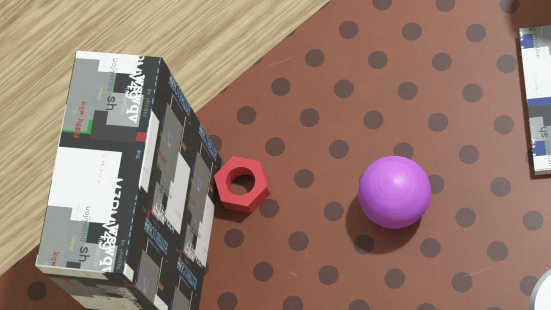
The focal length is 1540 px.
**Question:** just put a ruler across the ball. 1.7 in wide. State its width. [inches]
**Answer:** 1.7 in

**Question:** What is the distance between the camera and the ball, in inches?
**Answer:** 35.8 in

